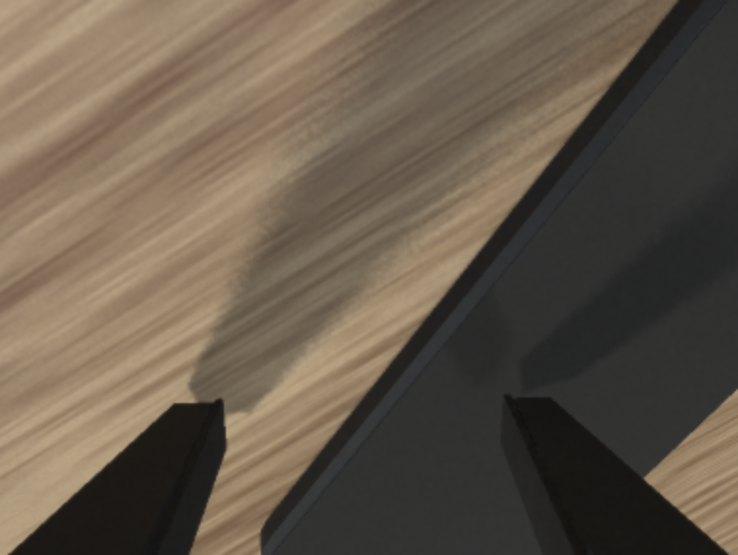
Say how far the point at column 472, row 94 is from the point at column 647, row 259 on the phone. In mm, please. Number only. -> 45
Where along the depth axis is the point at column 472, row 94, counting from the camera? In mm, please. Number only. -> 102
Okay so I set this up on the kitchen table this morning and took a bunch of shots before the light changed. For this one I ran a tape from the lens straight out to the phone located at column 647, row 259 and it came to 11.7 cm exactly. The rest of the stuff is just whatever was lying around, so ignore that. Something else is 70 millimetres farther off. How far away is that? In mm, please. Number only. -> 187
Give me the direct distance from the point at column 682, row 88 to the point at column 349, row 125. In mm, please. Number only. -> 52
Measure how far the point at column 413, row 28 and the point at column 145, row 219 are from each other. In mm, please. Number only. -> 49
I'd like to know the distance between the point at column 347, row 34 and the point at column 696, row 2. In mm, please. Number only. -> 52
